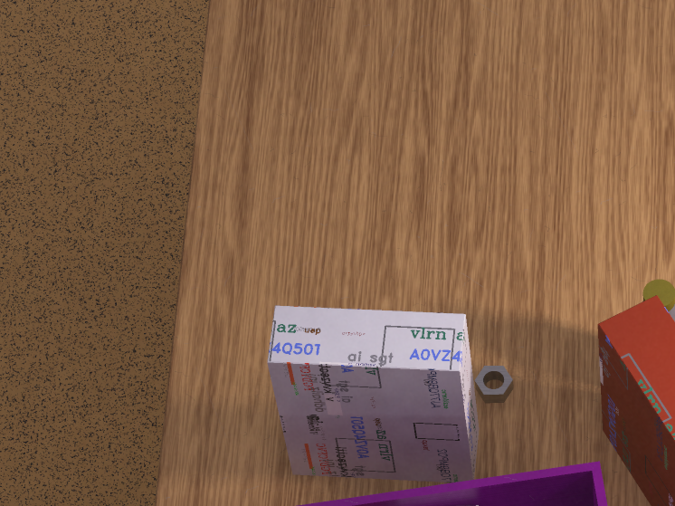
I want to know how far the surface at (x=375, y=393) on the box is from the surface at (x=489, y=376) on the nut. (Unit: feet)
0.7 feet.
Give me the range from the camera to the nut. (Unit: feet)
10.2 feet.
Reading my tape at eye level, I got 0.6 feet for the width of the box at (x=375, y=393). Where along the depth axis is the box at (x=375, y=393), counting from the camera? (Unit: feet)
9.3 feet.
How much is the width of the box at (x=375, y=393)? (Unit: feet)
0.6 feet.
